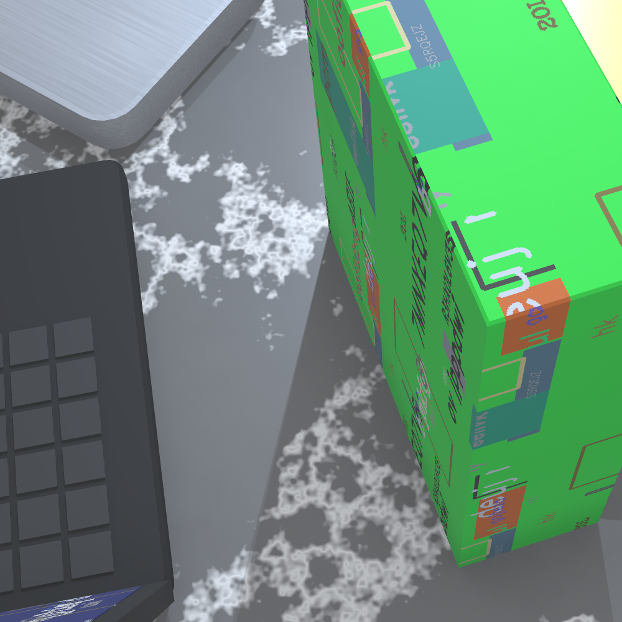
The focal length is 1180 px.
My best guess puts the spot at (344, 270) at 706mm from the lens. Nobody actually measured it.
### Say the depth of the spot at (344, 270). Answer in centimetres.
about 51.3 cm

